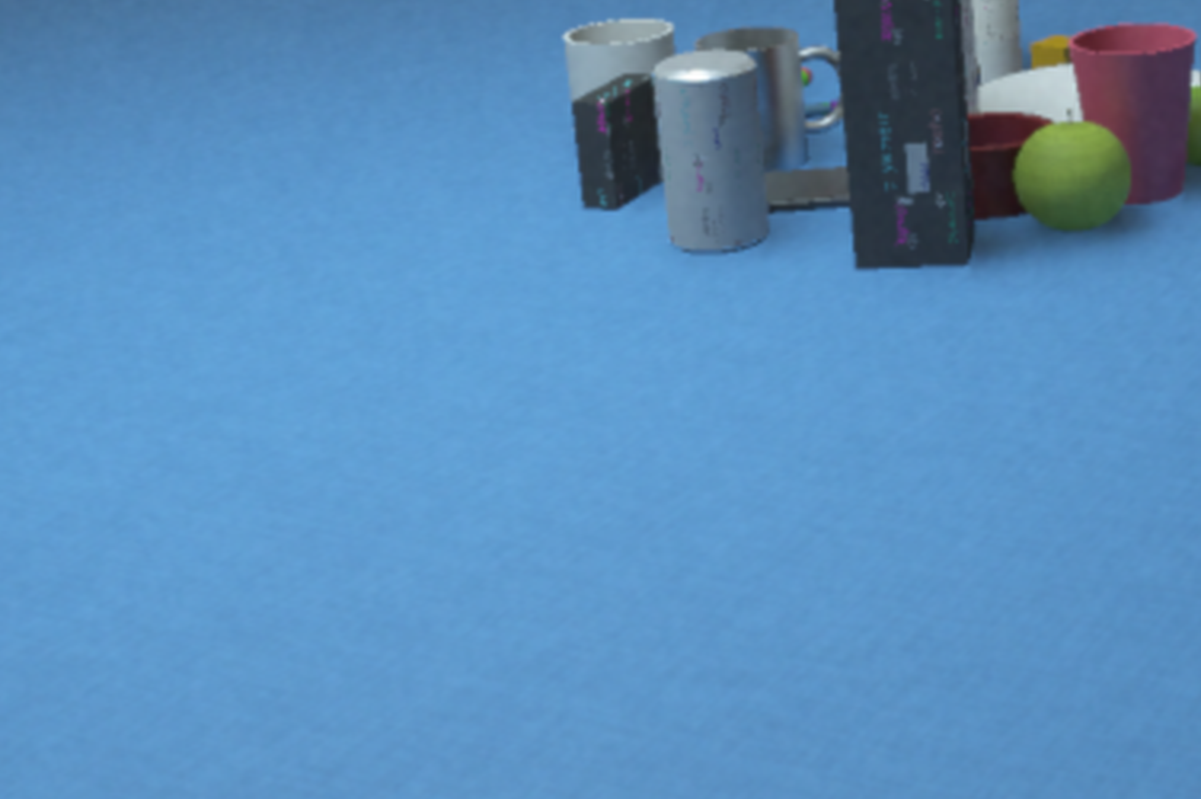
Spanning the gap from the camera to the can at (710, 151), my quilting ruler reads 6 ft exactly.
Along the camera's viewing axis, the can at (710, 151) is 6 ft out.
